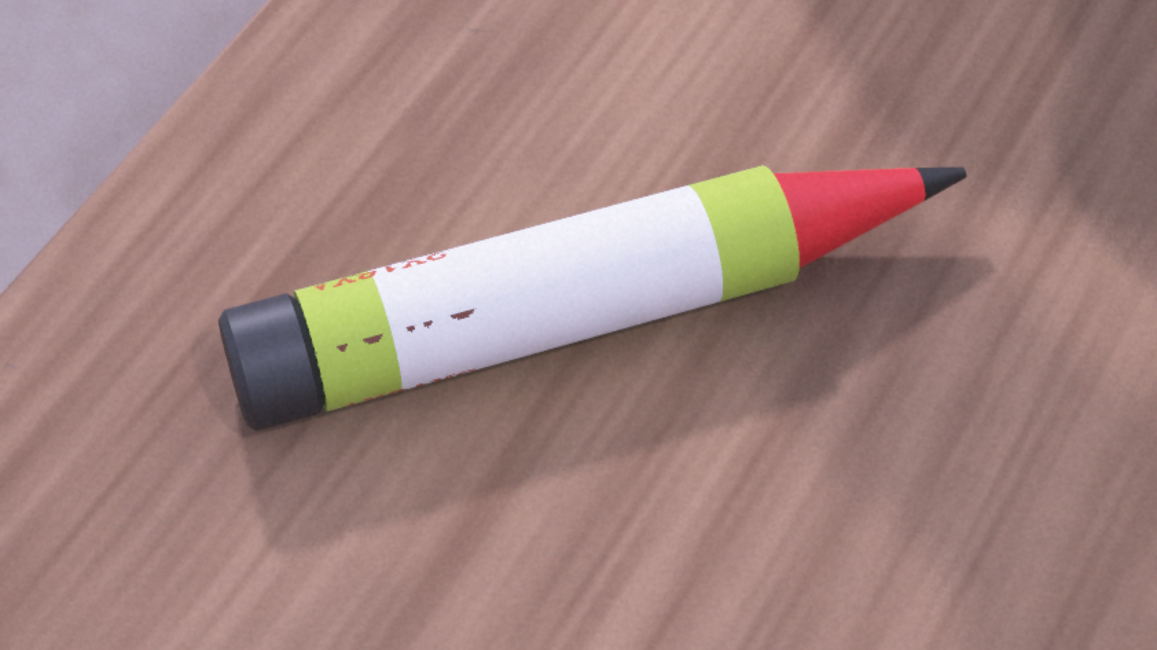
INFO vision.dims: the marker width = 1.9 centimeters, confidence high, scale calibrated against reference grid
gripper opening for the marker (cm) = 1.9
